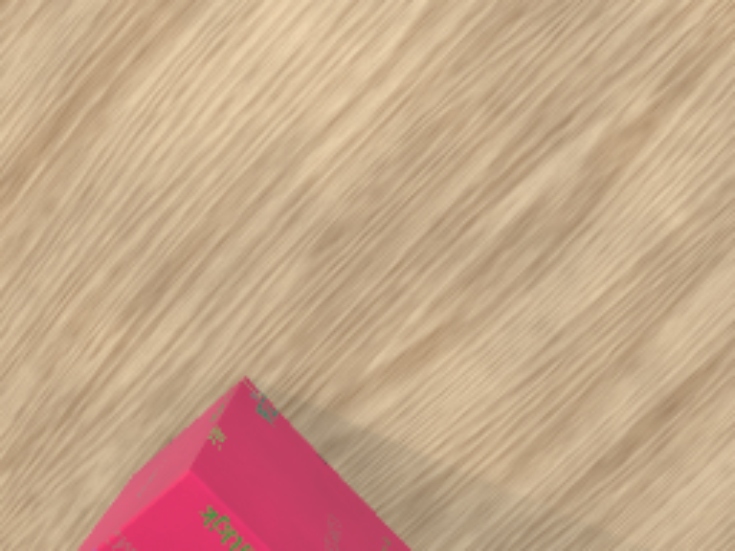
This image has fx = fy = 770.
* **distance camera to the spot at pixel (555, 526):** 25.8 centimetres
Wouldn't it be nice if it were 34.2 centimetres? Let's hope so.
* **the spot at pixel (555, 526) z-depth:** 25.8 centimetres
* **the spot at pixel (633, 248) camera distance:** 24.3 centimetres
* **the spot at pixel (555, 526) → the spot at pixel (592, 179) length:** 12.2 centimetres
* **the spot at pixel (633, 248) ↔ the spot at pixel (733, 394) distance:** 6.7 centimetres
